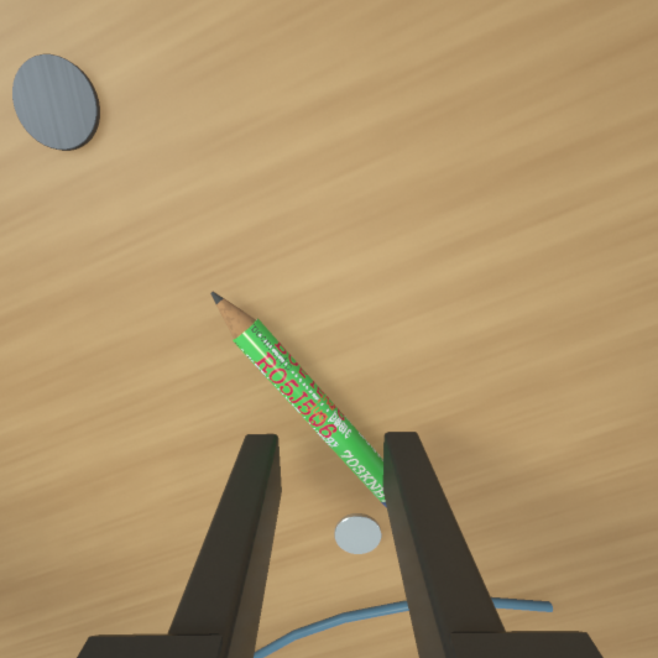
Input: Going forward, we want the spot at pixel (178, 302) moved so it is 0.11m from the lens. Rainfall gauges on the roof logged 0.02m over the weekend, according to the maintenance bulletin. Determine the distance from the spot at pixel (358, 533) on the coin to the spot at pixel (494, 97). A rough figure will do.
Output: Around 0.15m.
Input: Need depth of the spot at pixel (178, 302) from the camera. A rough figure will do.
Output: The camera is 0.12m from the spot at pixel (178, 302).
